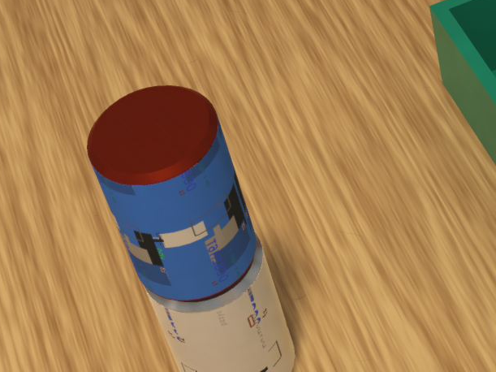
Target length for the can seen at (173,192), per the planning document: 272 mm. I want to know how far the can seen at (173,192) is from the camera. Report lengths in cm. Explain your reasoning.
True size ≈ 12.6 cm
Opposite edges: (134, 92), (218, 293)
Size in pixels = √((218 - 134)² + (293 - 92)²) = 218 px
Focal length ≈ 1570 px
Depth = focal length · true size / size in pixels = 1570 · 12.6 / 218 = 90.7 cm
